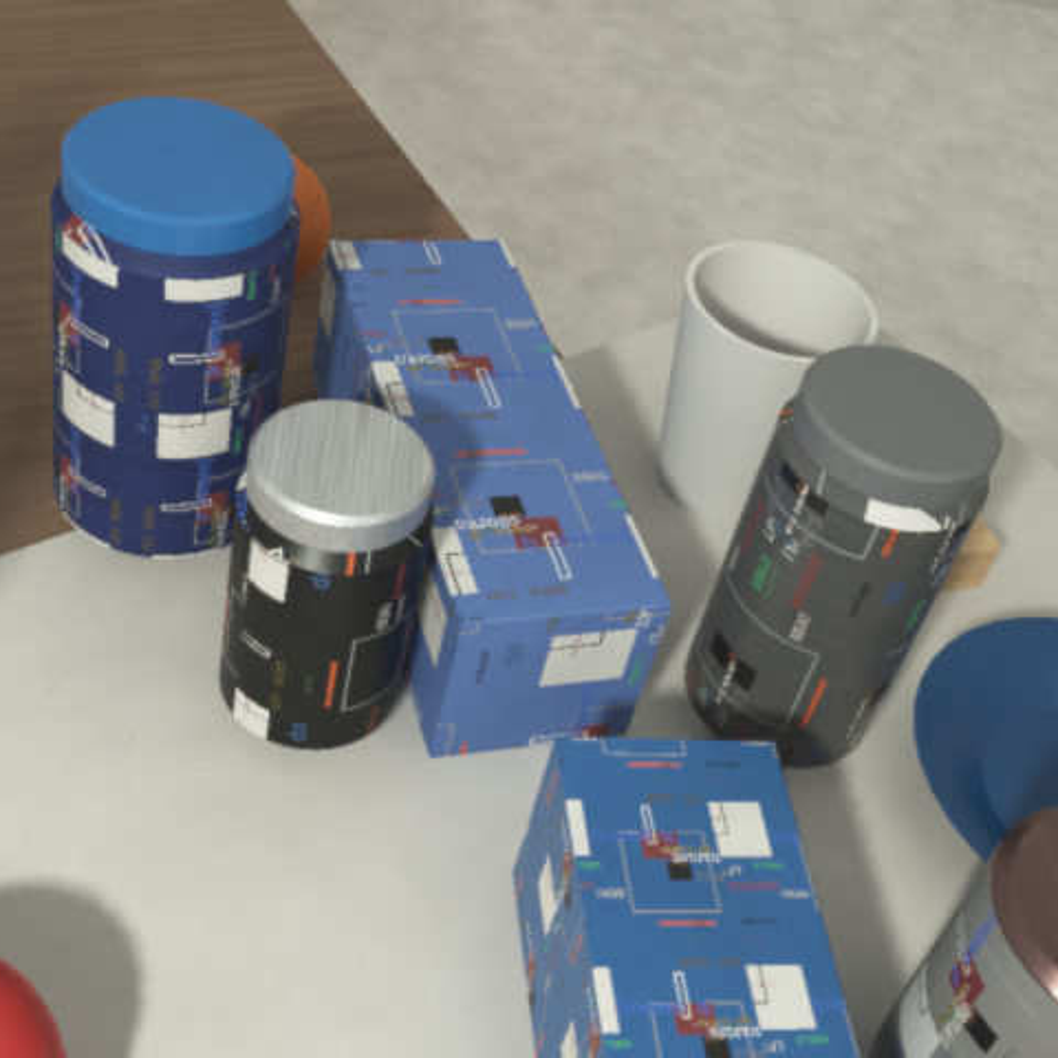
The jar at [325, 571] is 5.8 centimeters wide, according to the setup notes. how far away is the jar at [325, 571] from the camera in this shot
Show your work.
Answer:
Actual size = 5.8 cm (given)
Opposite edges: (230, 564), (419, 585)
Apparent size = √((419 - 230)² + (585 - 564)²) = 190 px
Focal length ≈ 1660 px
Distance = focal length × actual size / apparent size = 1660 × 5.8 / 190 = 50.7 cm
